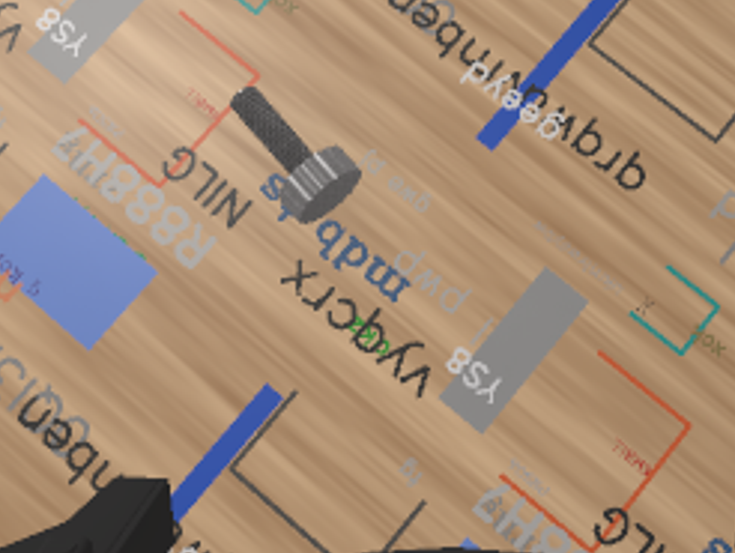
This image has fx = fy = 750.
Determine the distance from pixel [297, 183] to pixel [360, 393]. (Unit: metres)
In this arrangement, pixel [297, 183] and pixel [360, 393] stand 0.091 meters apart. 0.091 meters
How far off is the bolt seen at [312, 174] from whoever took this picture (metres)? About 0.301 meters
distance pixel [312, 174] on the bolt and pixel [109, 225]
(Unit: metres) About 0.101 meters
